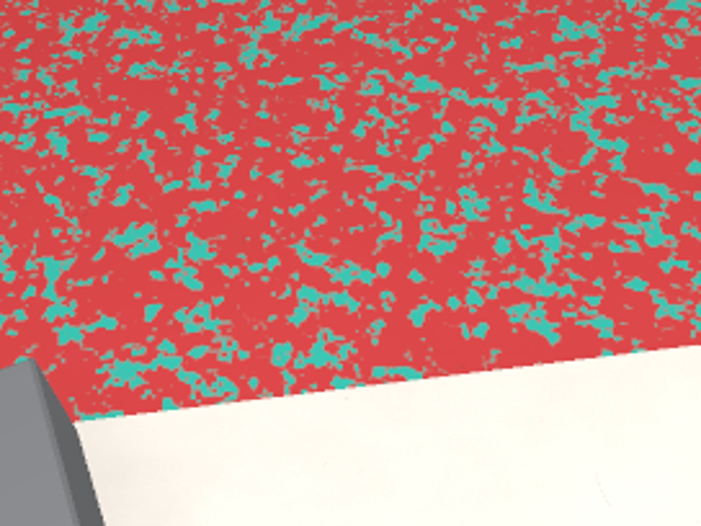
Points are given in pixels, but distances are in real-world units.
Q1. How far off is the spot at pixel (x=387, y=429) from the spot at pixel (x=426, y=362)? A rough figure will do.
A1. Around 3 centimetres.

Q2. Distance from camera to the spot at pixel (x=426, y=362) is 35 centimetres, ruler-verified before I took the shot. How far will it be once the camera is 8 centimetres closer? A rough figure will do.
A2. That would be 27 centimetres.

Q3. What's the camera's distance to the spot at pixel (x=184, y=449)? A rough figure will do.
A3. Depth: 32 centimetres.

